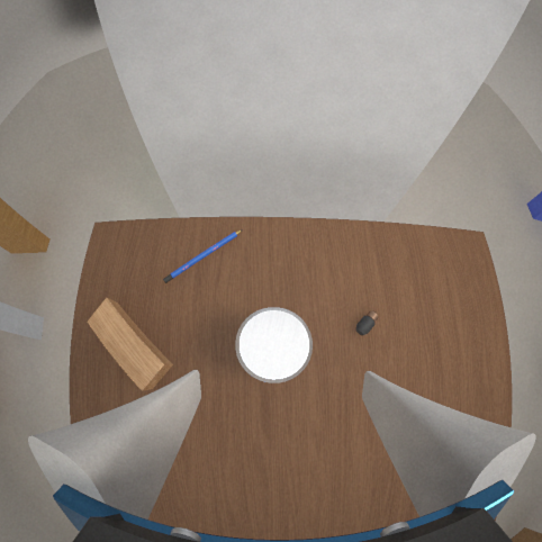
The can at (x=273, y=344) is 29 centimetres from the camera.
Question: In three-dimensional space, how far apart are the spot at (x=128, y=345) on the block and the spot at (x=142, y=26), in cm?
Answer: 70.8 centimetres

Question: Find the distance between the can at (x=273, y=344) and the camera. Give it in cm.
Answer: 29 centimetres

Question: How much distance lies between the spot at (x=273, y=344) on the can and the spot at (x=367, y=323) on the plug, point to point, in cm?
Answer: 20.6 centimetres

